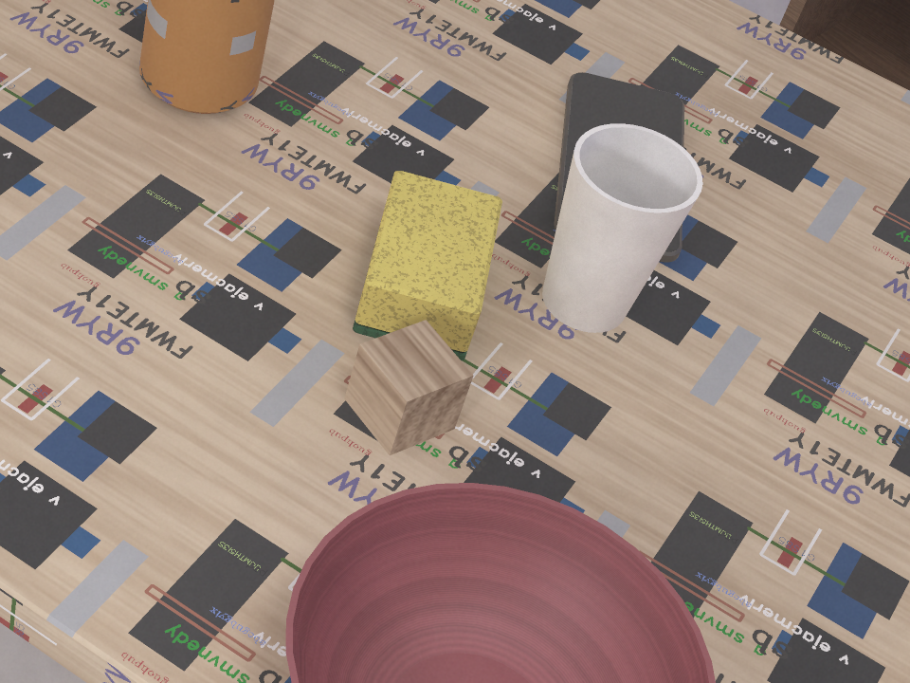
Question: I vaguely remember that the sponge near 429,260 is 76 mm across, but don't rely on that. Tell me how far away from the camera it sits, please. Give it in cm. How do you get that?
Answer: Actual size ≈ 6.1 cm
Endpoints: (374, 250), (486, 280)
Size in the image = √((486 − 374)² + (280 − 250)²) = 116 px
Focal length ≈ 1790 px
Depth = focal length × actual size ÷ size in the image = 1790 × 6.1 ÷ 116 = 94.1 cm
